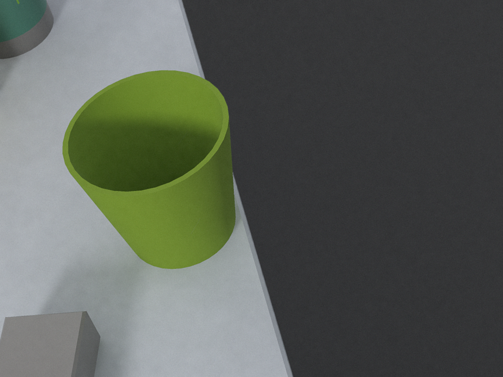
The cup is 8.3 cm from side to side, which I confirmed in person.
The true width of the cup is 8.3 cm.
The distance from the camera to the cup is 63.9 cm.
